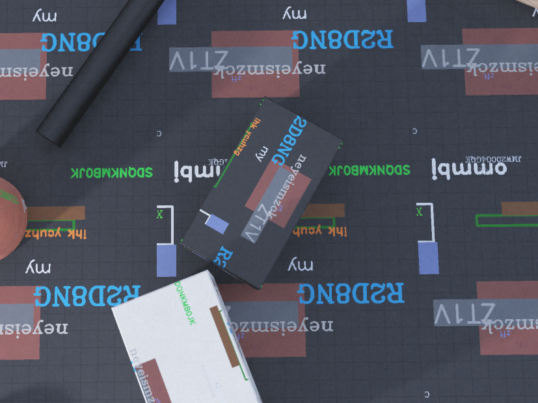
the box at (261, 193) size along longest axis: 12.9 centimetres.
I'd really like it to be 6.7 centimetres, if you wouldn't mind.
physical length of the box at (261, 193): 12.9 centimetres.
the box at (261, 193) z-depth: 59.7 centimetres.
